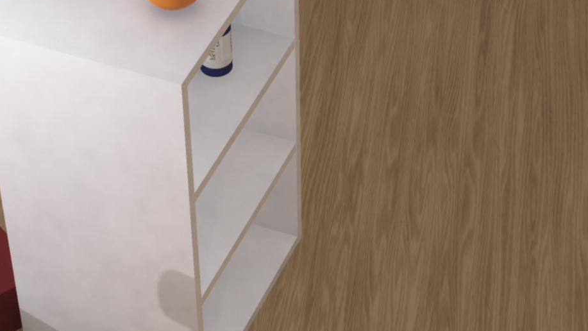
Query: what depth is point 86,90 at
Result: 7.7 ft
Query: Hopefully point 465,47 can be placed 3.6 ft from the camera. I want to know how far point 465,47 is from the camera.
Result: 10.7 ft
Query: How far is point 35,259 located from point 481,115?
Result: 2.8 ft
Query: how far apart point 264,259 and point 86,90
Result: 2 ft
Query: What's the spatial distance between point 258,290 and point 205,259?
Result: 0.8 ft
